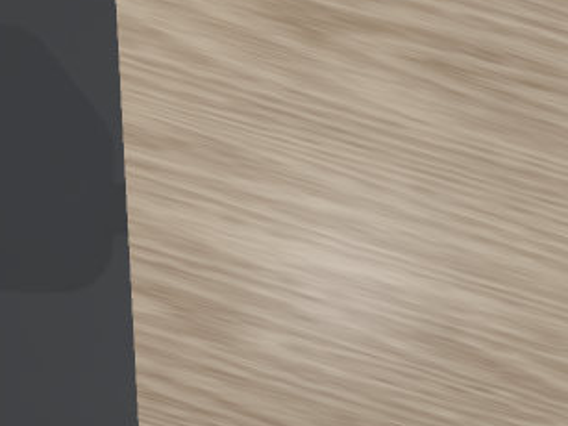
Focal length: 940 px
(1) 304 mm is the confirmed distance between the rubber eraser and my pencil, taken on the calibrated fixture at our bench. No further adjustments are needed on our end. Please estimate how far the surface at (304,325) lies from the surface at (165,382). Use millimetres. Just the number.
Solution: 155
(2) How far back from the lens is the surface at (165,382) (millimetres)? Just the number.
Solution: 953
